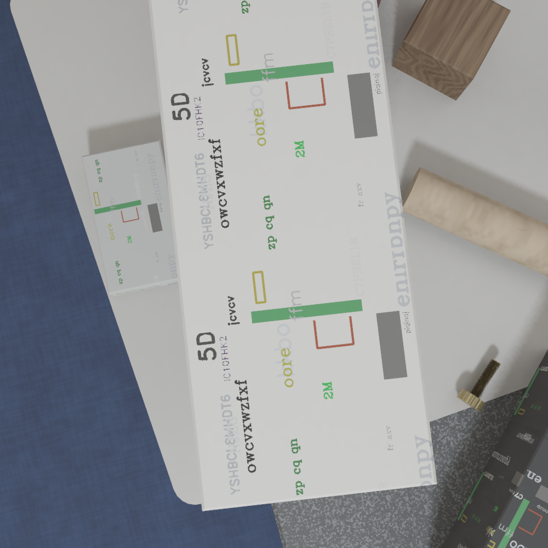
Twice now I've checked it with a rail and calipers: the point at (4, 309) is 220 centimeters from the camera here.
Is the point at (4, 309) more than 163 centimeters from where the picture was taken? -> yes
